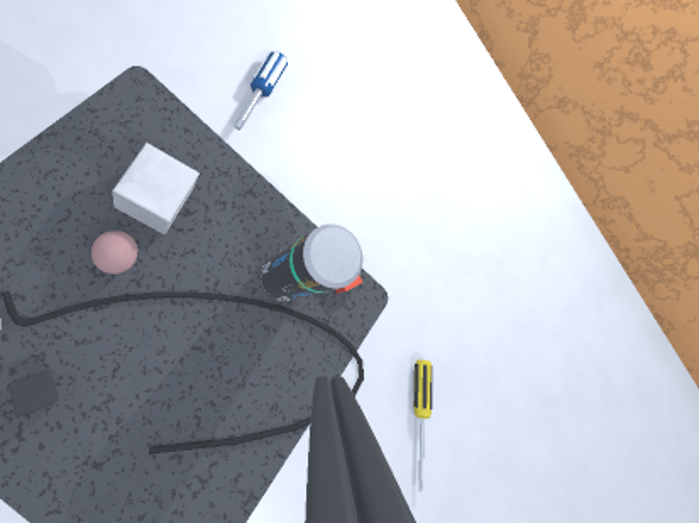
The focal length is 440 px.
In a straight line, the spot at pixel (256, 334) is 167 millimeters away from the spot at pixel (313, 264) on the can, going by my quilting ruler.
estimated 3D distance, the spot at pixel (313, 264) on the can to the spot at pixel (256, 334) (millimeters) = 167
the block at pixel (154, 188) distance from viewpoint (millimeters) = 439
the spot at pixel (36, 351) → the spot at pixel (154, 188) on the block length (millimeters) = 201
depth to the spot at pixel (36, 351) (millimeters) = 425
